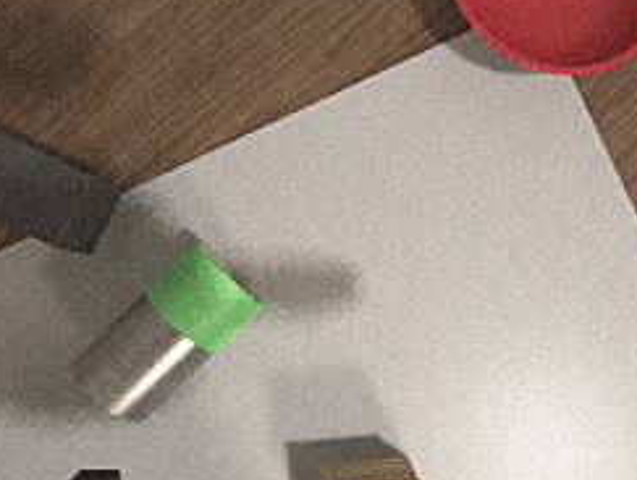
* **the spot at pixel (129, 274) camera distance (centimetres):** 23
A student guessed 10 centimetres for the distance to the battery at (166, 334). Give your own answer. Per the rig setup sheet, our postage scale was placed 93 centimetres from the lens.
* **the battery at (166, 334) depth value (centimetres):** 19
